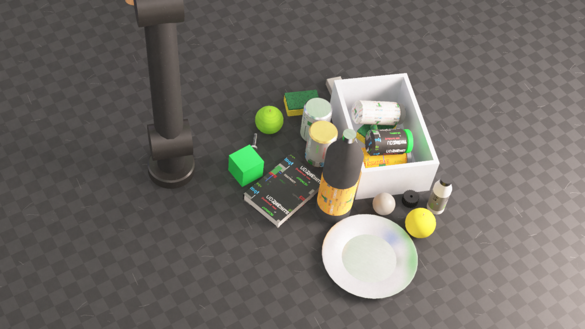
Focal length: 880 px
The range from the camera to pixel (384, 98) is 2.4 meters.
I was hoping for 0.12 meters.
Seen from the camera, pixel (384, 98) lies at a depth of 2.4 meters.
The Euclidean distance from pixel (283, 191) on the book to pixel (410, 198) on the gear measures 0.32 meters.
